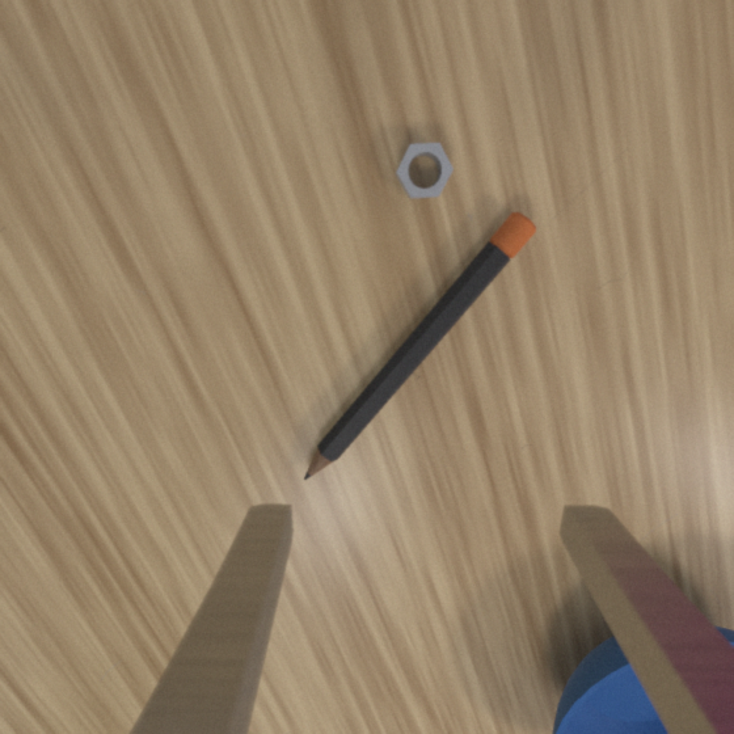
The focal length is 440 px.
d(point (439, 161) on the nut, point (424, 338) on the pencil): 59 millimetres
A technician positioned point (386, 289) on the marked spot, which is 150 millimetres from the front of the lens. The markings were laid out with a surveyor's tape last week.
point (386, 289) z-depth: 150 millimetres
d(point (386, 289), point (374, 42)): 71 millimetres
